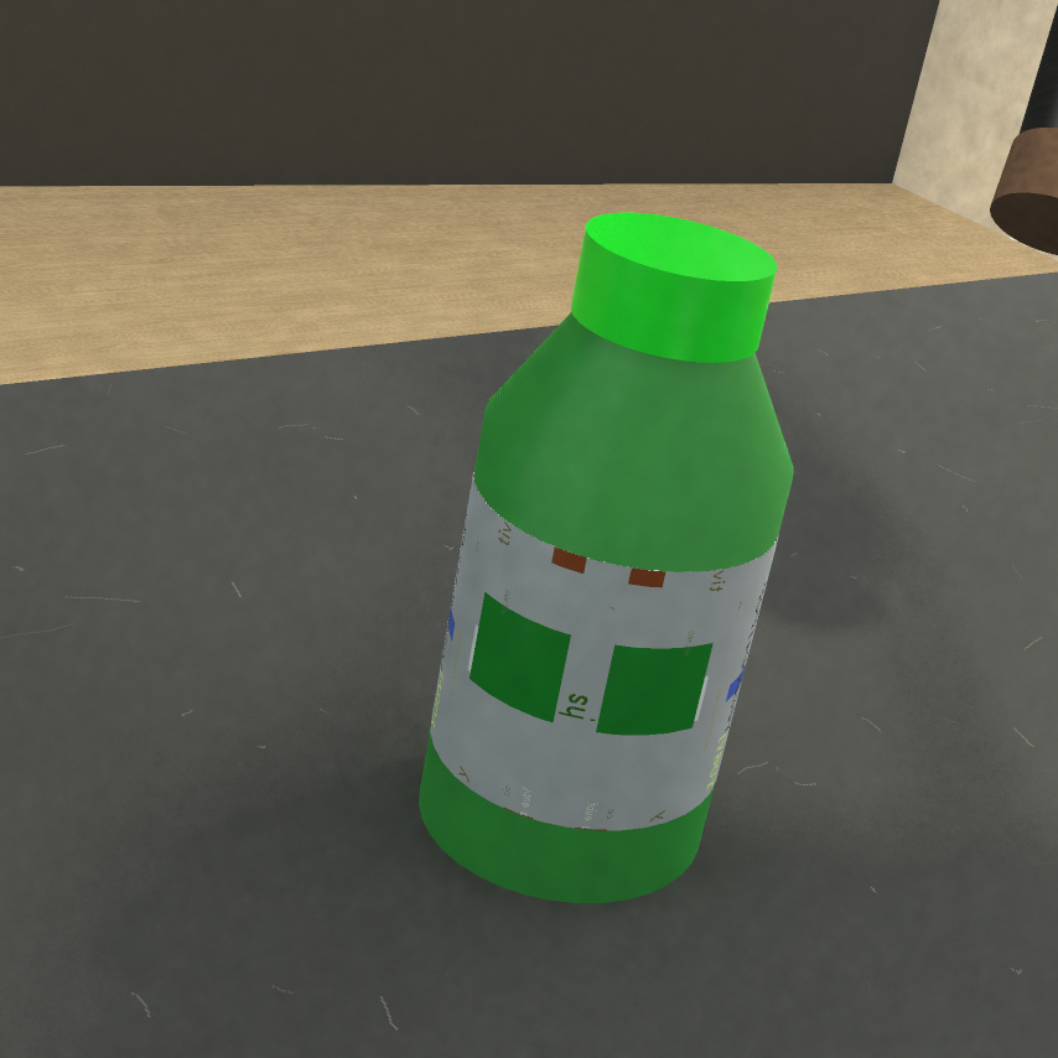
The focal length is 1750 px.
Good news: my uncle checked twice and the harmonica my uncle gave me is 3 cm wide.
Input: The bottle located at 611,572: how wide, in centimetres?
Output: About 4.9 cm
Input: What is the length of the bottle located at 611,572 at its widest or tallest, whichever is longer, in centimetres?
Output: About 11.3 cm
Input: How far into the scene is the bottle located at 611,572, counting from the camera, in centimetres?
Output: About 26.4 cm
